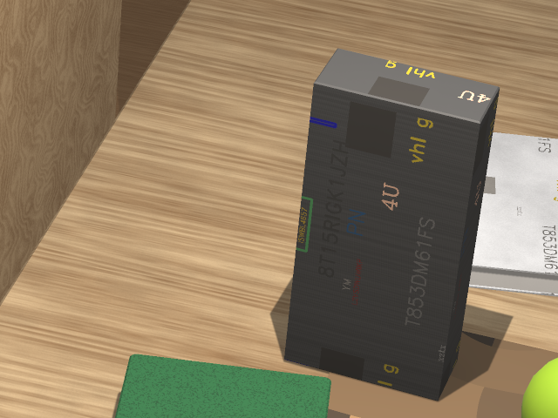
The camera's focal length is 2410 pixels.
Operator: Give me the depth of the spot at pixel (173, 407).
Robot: 1.21 m
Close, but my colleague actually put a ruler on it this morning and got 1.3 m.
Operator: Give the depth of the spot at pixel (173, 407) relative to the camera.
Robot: 1.3 m
